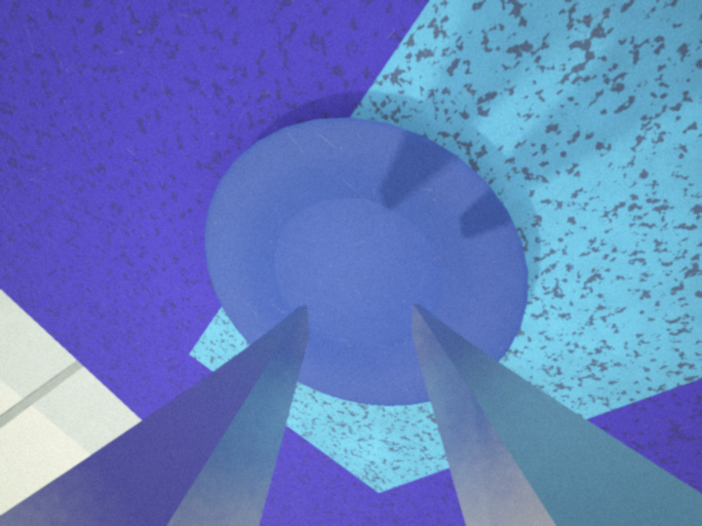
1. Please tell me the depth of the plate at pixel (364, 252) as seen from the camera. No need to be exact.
21 cm
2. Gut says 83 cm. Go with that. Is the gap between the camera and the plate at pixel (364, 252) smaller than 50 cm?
yes
